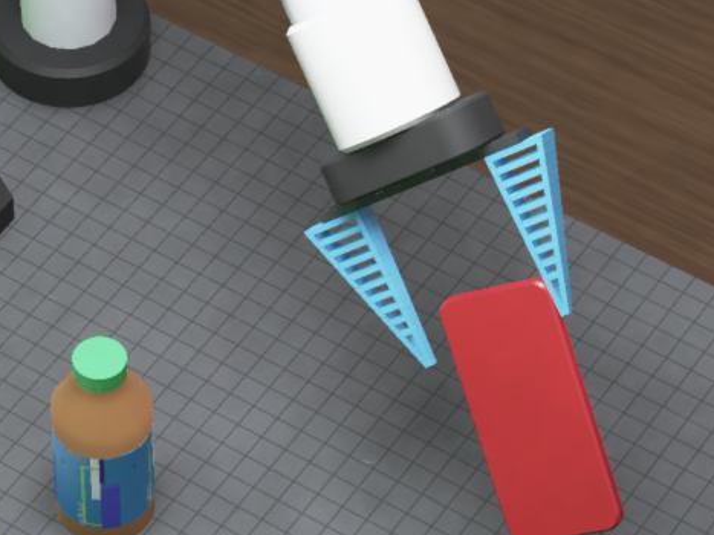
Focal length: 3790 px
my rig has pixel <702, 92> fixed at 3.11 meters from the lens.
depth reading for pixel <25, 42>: 2.24 meters.
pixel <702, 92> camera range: 3.11 meters.
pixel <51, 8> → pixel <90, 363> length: 0.32 meters.
